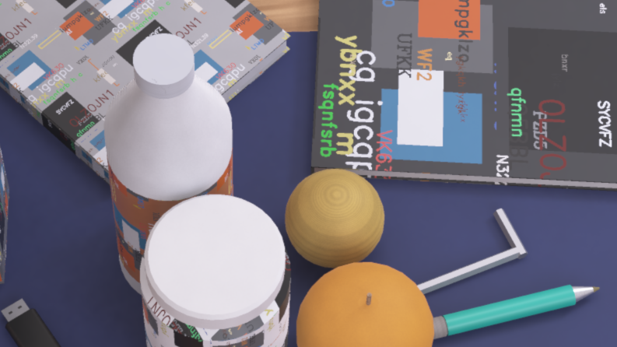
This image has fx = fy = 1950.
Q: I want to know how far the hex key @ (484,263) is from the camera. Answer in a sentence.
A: The hex key @ (484,263) is at a depth of 113.1 centimeters.
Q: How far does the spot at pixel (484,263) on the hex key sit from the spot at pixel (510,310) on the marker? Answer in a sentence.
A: The distance from the spot at pixel (510,310) on the marker to the spot at pixel (484,263) on the hex key is 3.5 centimeters.
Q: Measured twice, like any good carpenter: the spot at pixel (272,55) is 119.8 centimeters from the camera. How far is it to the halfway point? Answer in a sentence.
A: That comes to 59.9 centimeters.
